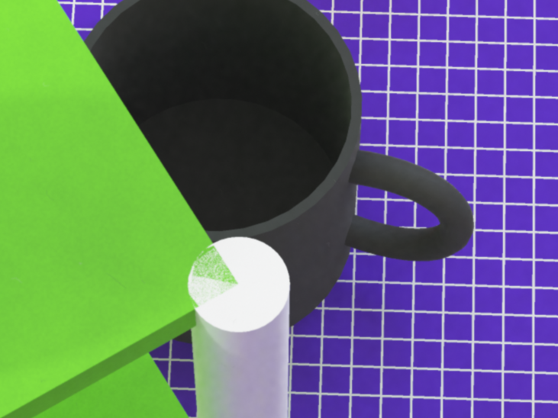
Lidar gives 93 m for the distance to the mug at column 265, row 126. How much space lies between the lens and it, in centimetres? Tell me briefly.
I think there's been a mix-up: it looks like 93.4 centimeters, not 93 m.
